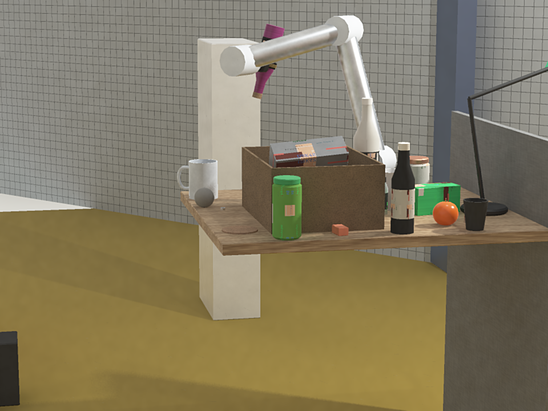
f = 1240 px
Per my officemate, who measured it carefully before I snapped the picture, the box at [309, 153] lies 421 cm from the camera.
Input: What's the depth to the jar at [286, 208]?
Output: 394 cm
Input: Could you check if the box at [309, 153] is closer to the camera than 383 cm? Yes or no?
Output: no
